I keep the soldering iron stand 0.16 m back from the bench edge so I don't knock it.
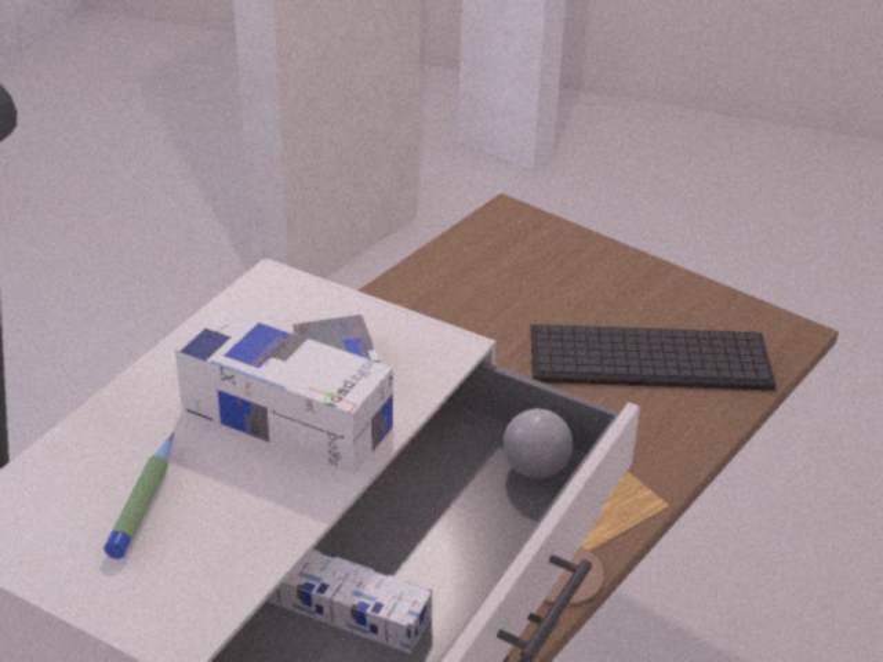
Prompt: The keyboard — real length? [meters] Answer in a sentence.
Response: The span of the keyboard along its longest direction is 0.355 m.

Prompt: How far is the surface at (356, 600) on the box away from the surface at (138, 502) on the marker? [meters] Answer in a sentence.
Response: From the surface at (356, 600) on the box to the surface at (138, 502) on the marker it is 0.2 m.

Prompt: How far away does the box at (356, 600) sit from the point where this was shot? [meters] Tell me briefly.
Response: The box at (356, 600) is at a depth of 1.103 m.

